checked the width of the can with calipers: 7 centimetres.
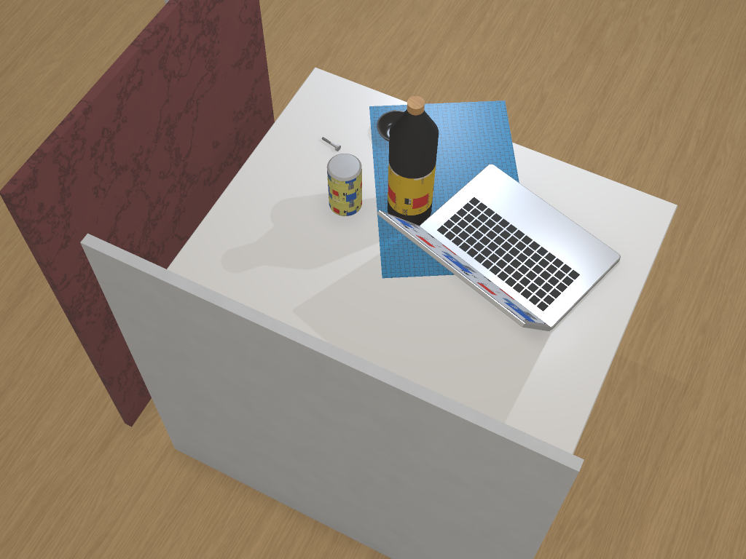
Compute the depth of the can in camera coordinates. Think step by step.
Physical span = 7.0 cm (your figure)
Edge pixels: (328, 184), (361, 184)
Apparent span = 361 - 328 = 33 px
Focal length ≈ 960 px
Depth = focal length · physical span / apparent span = 960 · 7.0 / 33 = 203.6 cm
